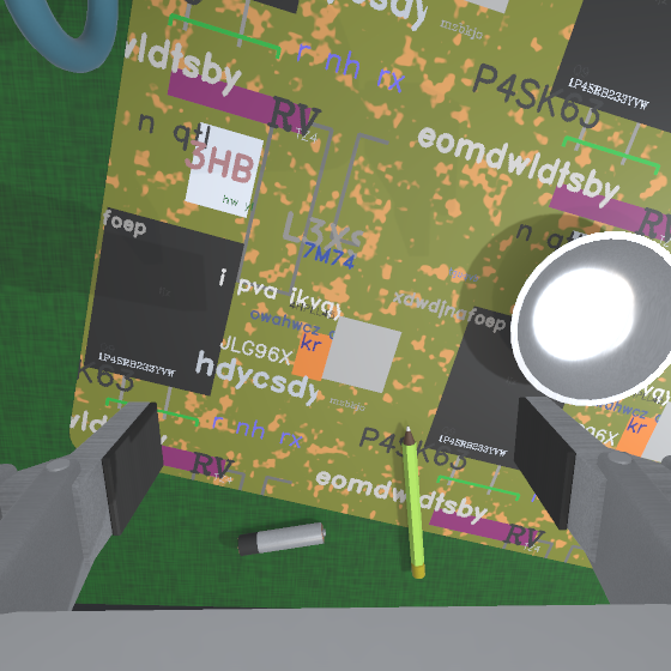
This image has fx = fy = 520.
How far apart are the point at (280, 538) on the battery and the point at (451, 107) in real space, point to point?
It's about 22 cm.
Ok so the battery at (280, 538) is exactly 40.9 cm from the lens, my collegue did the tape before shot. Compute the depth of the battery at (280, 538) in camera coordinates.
Using the given value, 40.9 cm.
